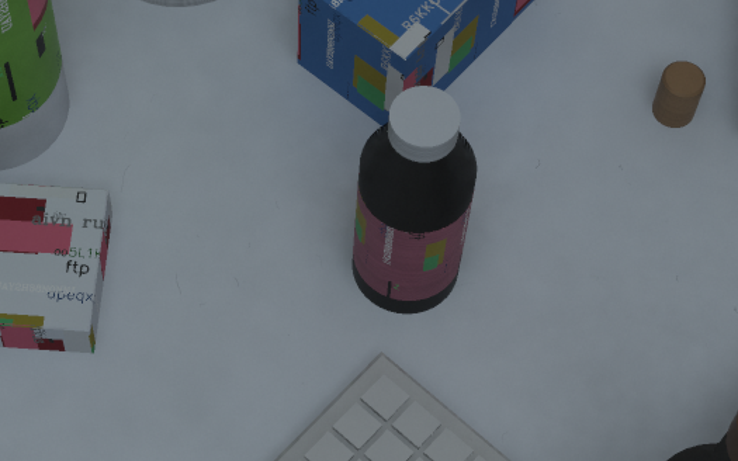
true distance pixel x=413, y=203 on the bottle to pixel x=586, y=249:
14.4 centimeters
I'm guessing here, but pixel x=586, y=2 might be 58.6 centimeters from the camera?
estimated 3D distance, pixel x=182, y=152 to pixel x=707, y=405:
28.3 centimeters
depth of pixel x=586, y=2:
98 centimeters
